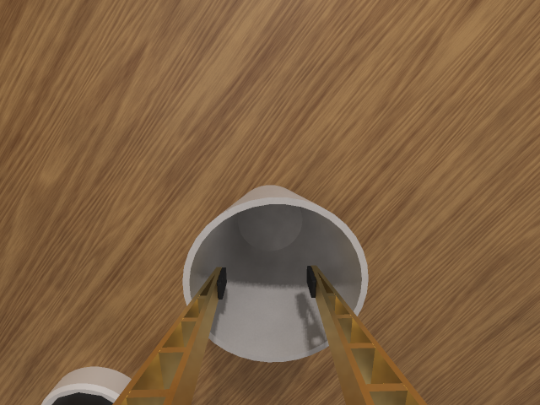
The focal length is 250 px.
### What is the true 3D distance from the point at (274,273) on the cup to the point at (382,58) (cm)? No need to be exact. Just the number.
18

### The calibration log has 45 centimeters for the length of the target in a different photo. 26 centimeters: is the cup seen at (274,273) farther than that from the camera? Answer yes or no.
no

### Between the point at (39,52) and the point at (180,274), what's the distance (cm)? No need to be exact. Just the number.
19

